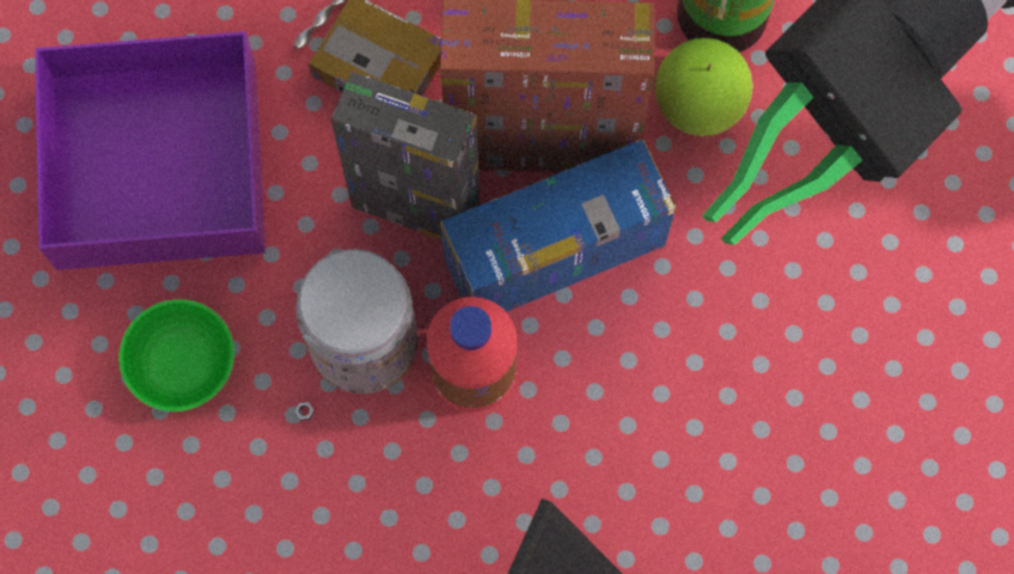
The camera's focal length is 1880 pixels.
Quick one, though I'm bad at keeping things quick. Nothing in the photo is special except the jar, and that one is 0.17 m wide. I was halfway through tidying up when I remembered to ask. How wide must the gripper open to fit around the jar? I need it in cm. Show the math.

Actual size = 17.0 cm (given)
Answer: 17.0 cm
